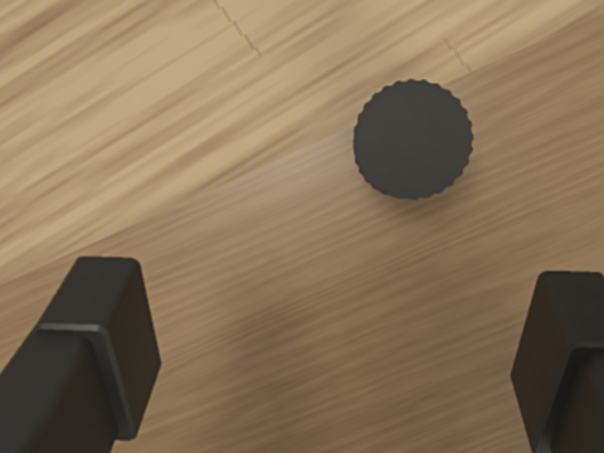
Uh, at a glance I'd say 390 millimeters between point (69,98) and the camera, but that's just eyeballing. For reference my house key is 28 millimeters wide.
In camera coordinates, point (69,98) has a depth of 162 millimeters.
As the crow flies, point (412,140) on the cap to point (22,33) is 111 millimeters.
